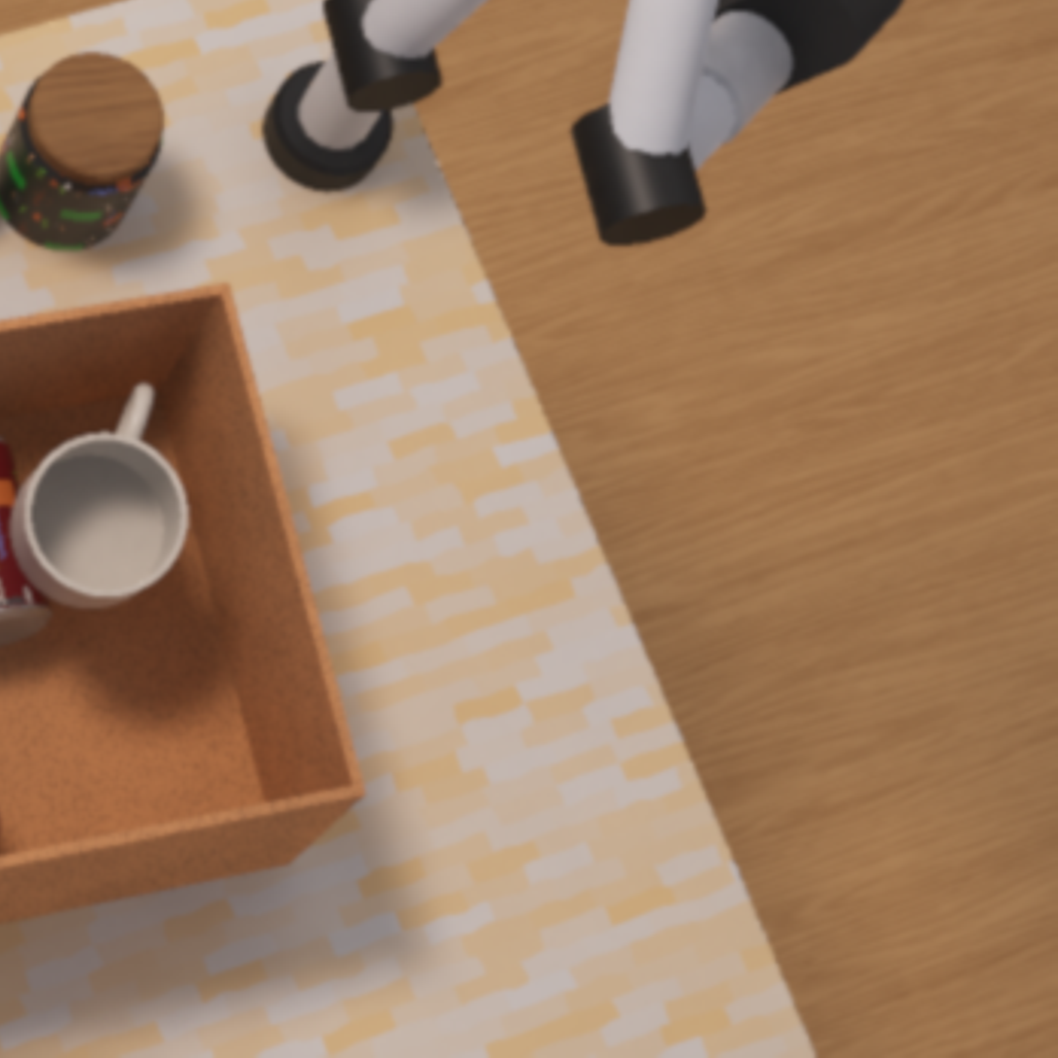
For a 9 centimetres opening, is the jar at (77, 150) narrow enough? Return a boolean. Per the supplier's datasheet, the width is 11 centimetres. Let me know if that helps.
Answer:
False
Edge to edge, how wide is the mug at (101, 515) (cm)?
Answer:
13
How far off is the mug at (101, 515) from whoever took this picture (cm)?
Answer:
319
